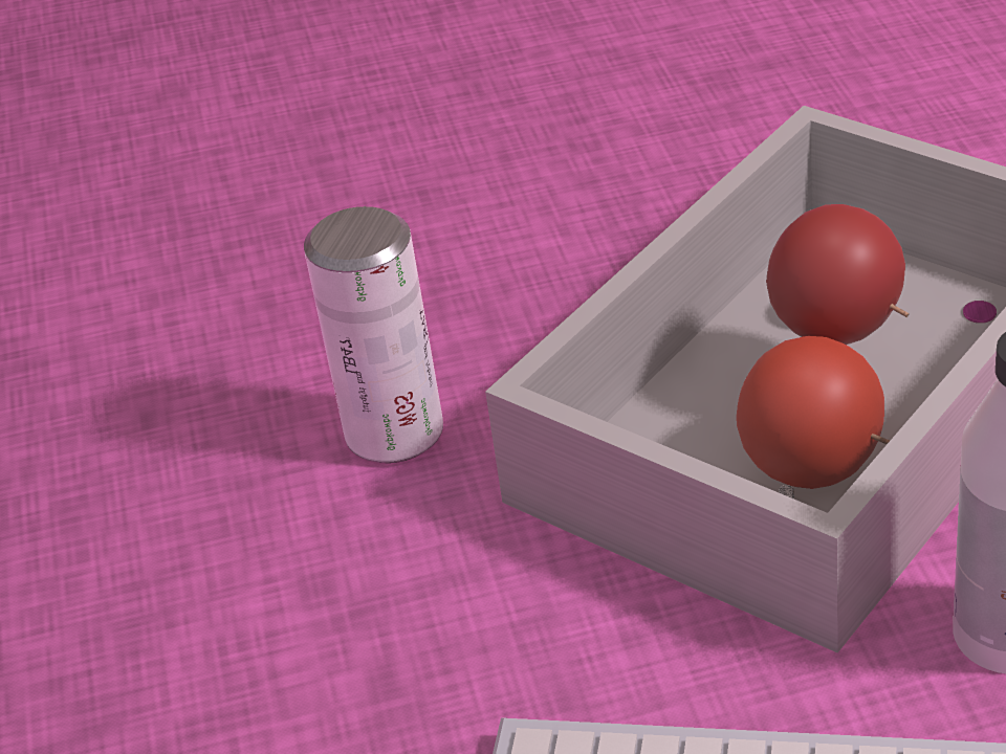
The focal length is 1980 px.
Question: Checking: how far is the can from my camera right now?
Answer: 39 in

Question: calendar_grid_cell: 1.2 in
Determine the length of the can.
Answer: 5 in

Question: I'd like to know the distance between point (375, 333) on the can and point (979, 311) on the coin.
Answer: 14 in

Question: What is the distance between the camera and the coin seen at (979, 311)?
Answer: 44 in

